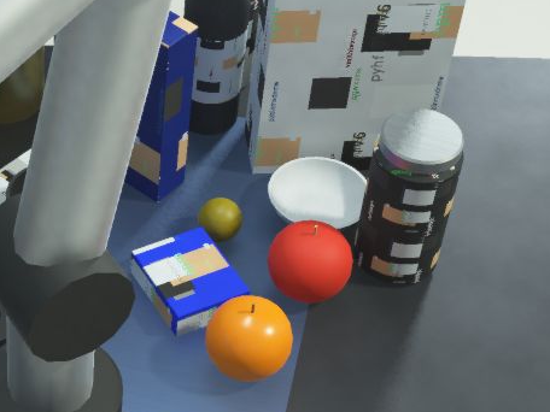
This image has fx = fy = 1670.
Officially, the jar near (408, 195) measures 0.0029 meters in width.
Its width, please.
It looks closer to 0.07 meters, so I'd double-check that 0.0029 meters.

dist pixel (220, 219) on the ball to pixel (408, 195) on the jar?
0.17 meters

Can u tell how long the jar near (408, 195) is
0.16 meters

